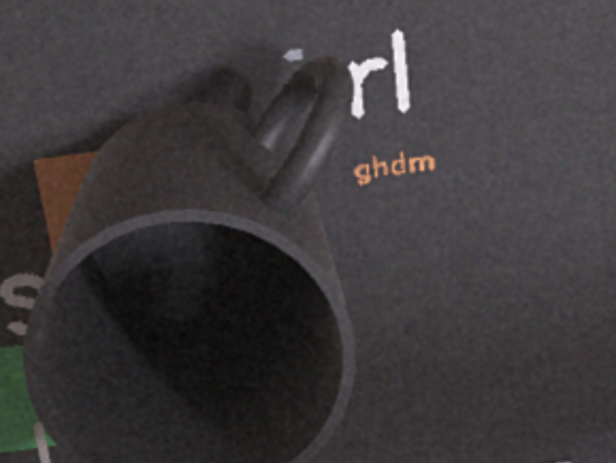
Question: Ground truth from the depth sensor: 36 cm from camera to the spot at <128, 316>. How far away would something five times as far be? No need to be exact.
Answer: 180 cm

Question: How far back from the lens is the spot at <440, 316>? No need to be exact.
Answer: 39 cm

